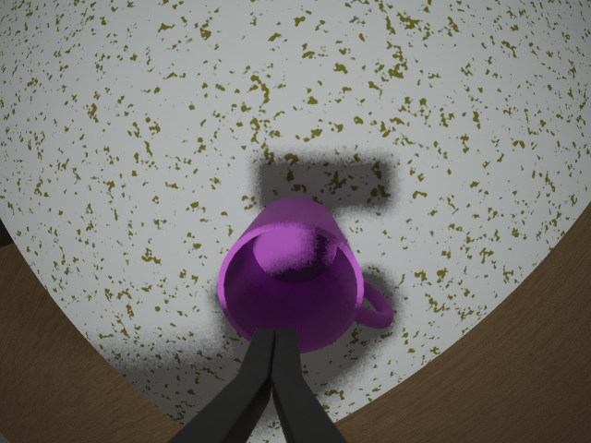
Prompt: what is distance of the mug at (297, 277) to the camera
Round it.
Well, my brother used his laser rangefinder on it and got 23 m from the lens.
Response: That 23 m doesn't fit this picture. I'd estimate 23cm.

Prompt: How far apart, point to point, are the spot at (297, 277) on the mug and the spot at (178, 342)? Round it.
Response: Approx. 13cm

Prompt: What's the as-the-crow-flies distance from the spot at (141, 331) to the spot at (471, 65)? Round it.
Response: Approx. 38cm

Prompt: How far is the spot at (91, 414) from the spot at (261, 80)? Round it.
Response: Approx. 237cm

